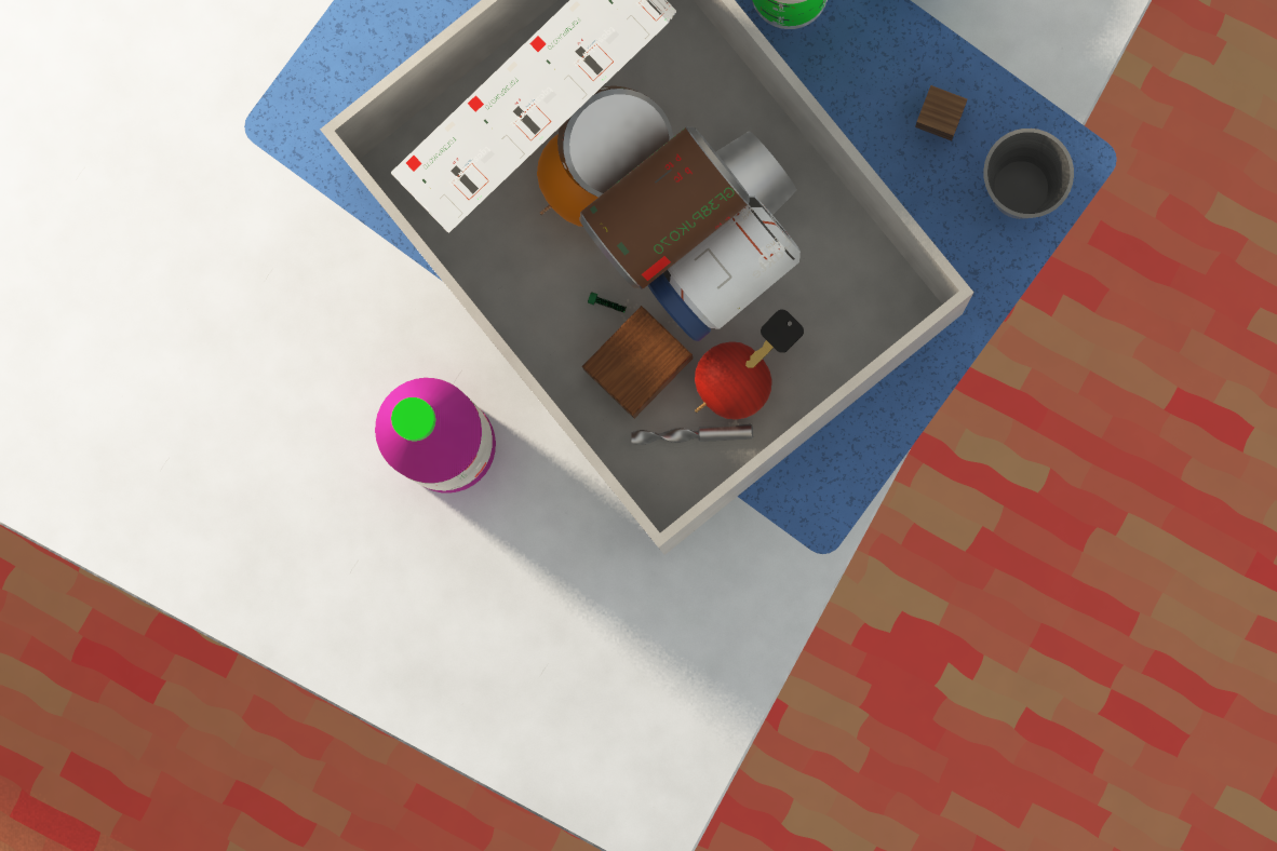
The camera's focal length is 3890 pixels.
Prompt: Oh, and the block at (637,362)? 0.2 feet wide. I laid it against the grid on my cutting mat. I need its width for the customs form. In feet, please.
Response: 0.2 feet

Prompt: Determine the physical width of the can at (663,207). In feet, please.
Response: 0.2 feet

